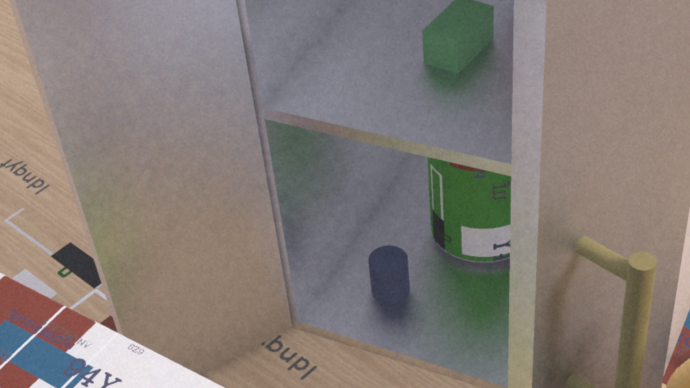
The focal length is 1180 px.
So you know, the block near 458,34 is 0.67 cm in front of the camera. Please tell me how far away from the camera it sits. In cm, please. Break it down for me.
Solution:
0.67 cm can't be right, so I'll go by the picture.
Physical size ≈ 3.1 cm
Edges: (438, 14), (477, 53)
Apparent size = √((477 - 438)² + (53 - 14)²) = 55 px
Depth = focal length × physical size / apparent size = 1180 × 3.1 / 55 = 66.5 cm
